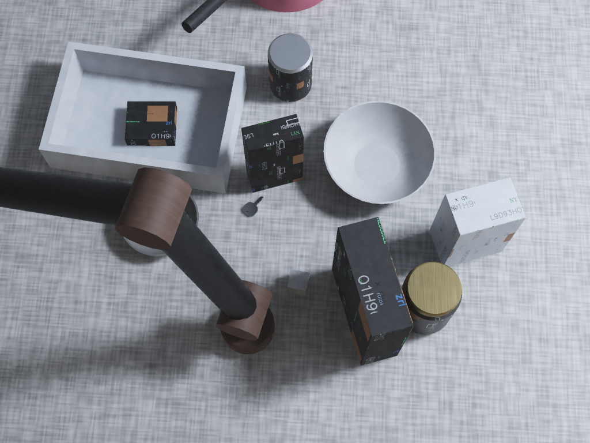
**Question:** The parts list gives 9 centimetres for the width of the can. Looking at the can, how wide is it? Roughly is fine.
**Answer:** 9 centimetres

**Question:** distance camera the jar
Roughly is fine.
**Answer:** Roughly 169 centimetres

